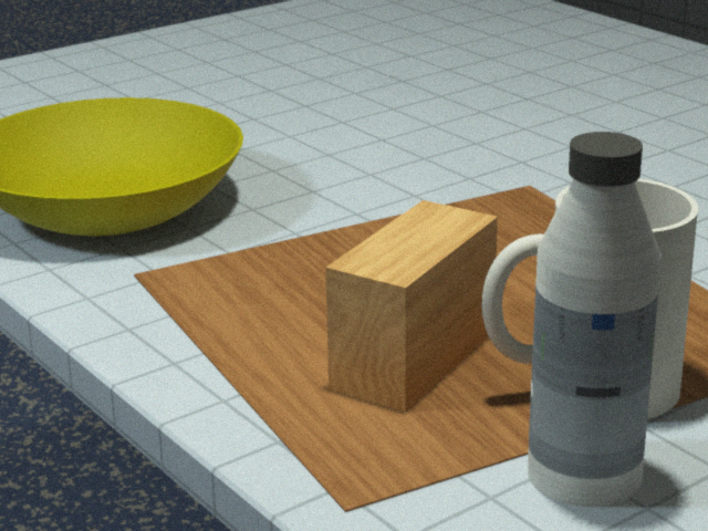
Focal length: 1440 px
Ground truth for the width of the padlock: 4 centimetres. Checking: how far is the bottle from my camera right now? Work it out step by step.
Physical size ≈ 5.1 cm
Endpoints: (534, 314), (655, 324)
Size in pixels = √((655 − 534)² + (324 − 314)²) = 121 px
Depth = focal length × physical size / size in pixels = 1440 × 5.1 / 121 = 60.7 cm
